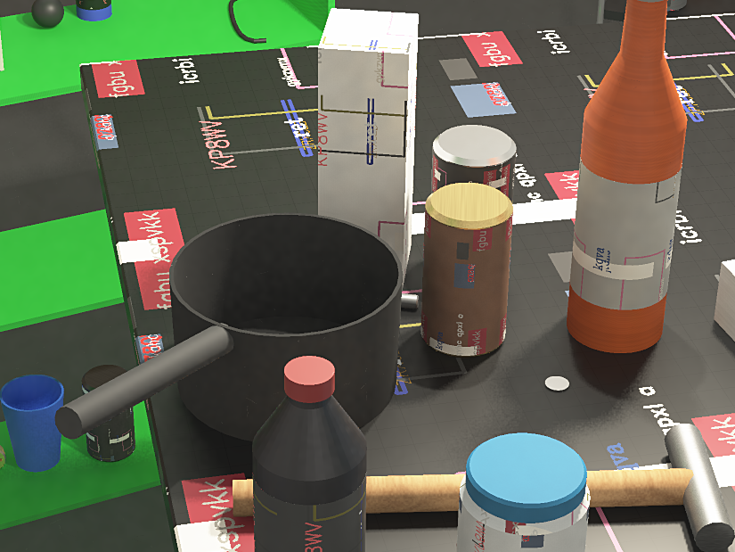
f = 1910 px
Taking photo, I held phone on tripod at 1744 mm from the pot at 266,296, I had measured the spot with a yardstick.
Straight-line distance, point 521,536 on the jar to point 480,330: 393 mm.
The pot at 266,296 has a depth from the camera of 1744 mm.
